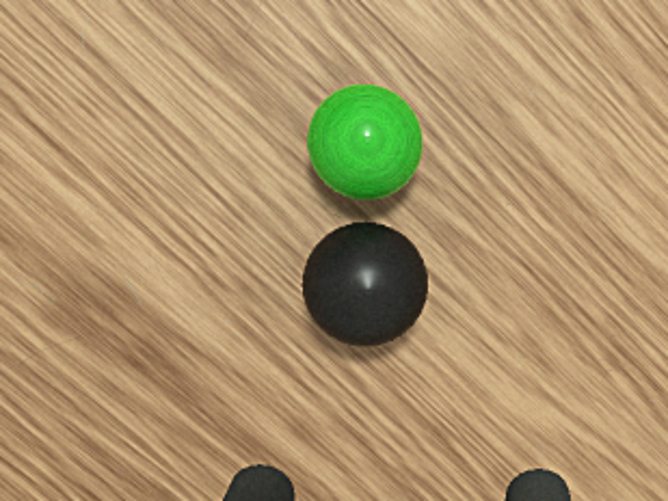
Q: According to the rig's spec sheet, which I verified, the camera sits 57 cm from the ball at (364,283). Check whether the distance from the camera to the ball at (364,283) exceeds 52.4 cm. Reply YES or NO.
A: YES.
